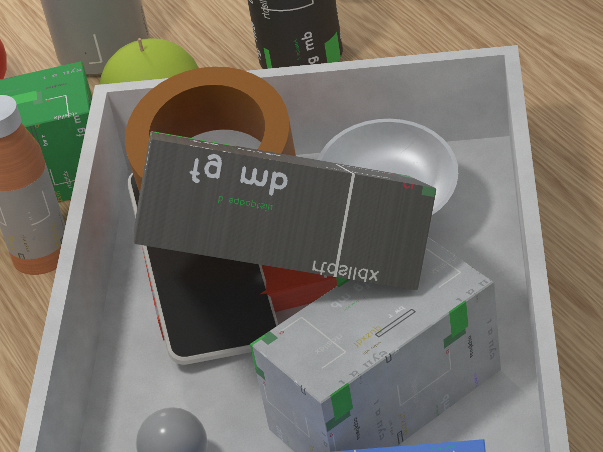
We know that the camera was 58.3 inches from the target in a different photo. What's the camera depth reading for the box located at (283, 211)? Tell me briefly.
It's roughly 35.4 inches from the lens.
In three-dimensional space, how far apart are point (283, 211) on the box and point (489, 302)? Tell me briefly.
About 5.3 inches apart.
